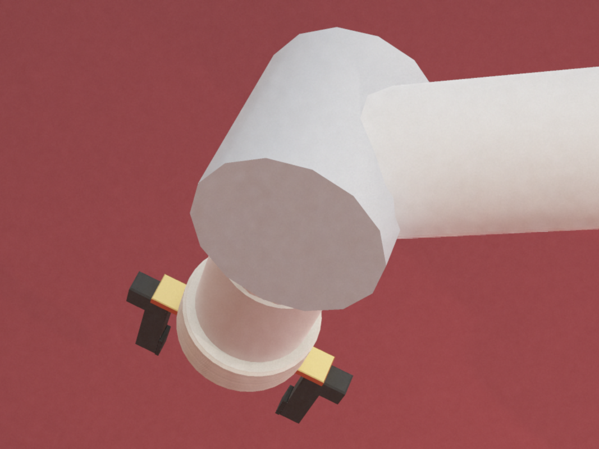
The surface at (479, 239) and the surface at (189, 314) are 38.2 cm apart.
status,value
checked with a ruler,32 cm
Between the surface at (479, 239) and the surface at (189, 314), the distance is 32 cm.
